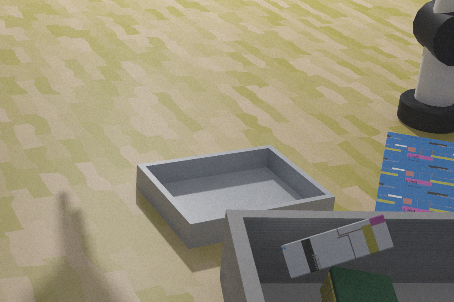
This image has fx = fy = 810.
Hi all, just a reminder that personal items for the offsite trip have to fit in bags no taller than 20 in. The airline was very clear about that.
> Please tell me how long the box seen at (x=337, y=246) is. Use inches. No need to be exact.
about 3 in
